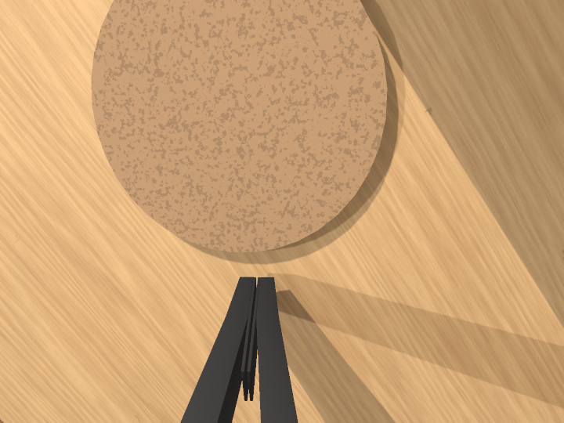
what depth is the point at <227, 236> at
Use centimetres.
roughly 10.4 centimetres

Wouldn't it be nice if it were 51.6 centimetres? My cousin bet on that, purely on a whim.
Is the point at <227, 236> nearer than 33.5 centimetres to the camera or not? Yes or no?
yes

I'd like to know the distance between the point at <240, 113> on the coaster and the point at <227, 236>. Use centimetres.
roughly 4.2 centimetres

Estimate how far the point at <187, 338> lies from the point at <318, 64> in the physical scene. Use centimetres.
roughly 11.5 centimetres

